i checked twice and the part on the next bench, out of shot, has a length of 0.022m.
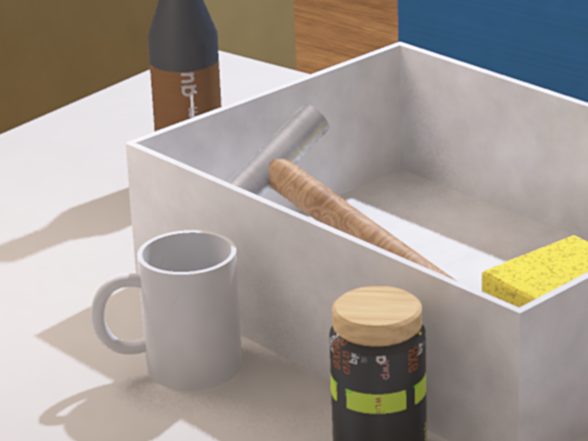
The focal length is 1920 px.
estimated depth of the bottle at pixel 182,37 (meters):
1.61
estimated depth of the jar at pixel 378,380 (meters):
1.22
